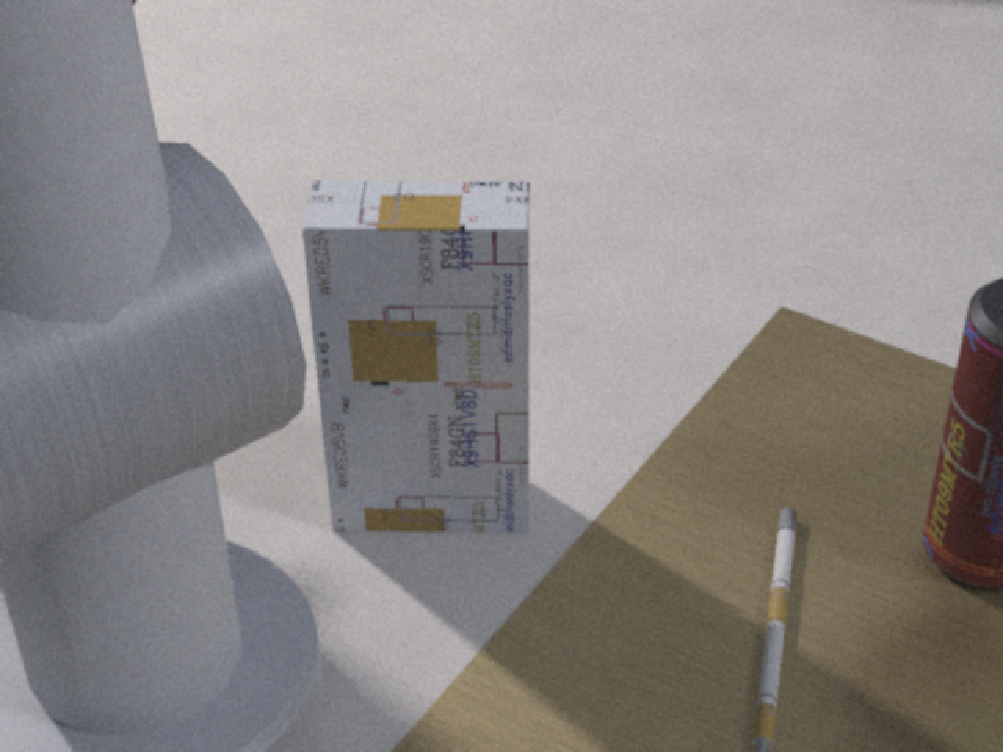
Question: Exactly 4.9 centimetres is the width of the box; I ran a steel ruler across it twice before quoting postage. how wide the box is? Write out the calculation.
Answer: Physical size ≈ 4.9 cm (given)
No estimate is needed, so the answer is 4.9 cm.
